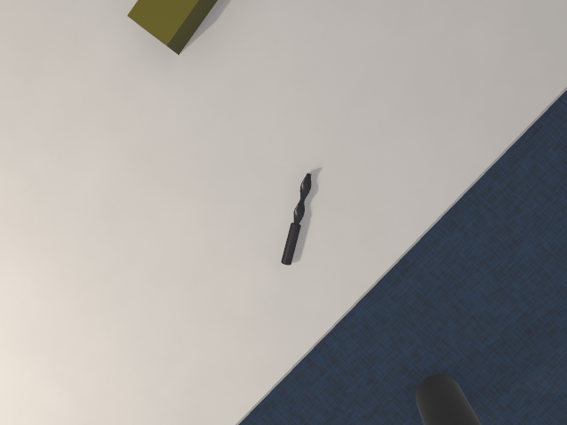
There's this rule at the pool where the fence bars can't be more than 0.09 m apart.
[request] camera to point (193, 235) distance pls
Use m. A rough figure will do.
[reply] 0.44
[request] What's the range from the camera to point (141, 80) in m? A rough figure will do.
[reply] 0.44
